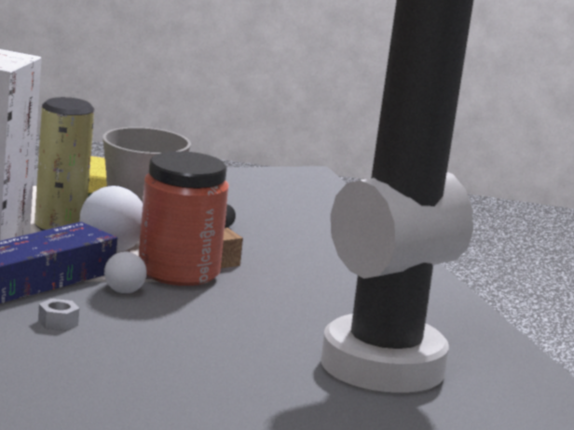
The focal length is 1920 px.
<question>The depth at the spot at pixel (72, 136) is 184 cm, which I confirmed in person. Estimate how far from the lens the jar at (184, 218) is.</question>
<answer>approximately 175 cm</answer>
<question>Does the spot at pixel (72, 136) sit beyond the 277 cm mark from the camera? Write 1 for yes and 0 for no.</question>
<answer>0</answer>
